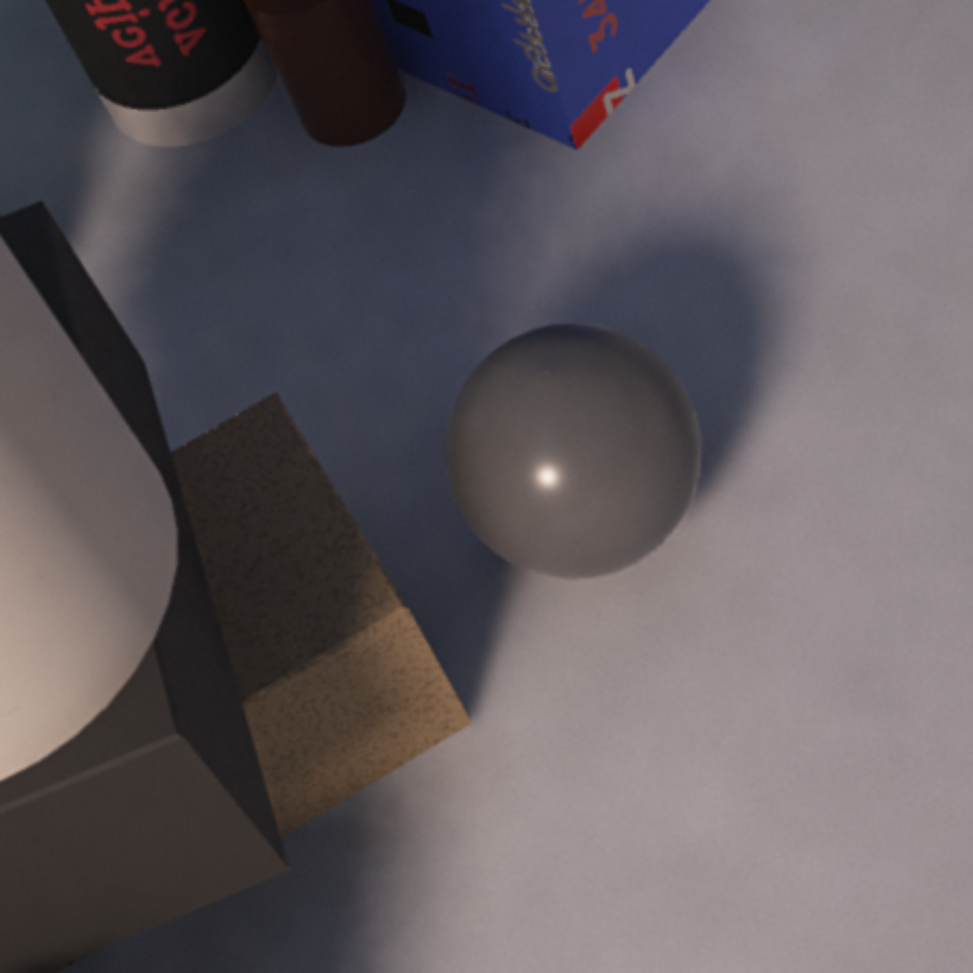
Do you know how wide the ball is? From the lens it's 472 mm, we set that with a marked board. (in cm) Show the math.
Distance from the camera ≈ 47.2 cm, as given
Opposite edges: (483, 361), (663, 541)
Size in the image = √((663 − 483)² + (541 − 361)²) = 255 px
Focal length ≈ 2190 px
Real size = distance from the camera × size in the image ÷ focal length = 47.2 × 255 ÷ 2190 = 5.5 cm
